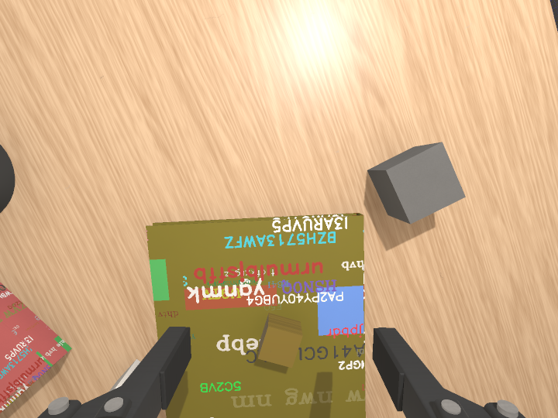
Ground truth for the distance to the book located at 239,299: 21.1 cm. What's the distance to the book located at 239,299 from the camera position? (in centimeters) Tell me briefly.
21.1 cm, going by the figure you gave.
